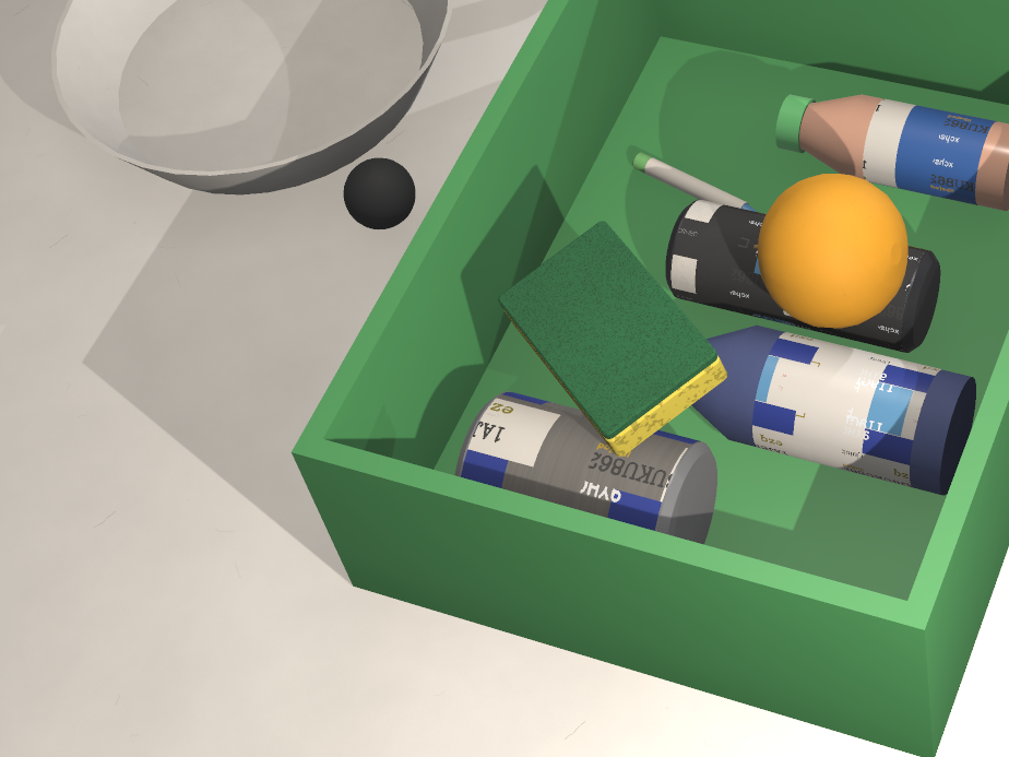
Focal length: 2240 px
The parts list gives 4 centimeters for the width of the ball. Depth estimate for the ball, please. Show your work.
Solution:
True span ≈ 4.0 cm (your figure)
Opposite edges: (344, 193), (415, 193)
Span in pixels = 415 − 344 = 71 px
Distance from the camera = focal length × true span ÷ span in pixels = 2240 × 4.0 ÷ 71 = 126.2 cm
